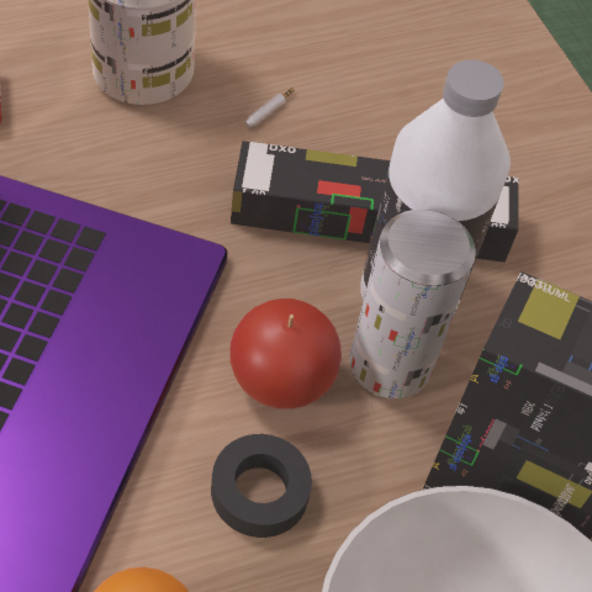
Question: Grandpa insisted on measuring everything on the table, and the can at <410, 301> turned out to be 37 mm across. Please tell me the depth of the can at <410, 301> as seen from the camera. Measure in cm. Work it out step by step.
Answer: Real size = 3.7 cm (as stated)
Opposite edges: (367, 288), (451, 319)
Apparent size = √((451 - 367)² + (319 - 288)²) = 90 px
Focal length ≈ 1160 px
Depth = focal length · real size / apparent size = 1160 · 3.7 / 90 = 47.7 cm
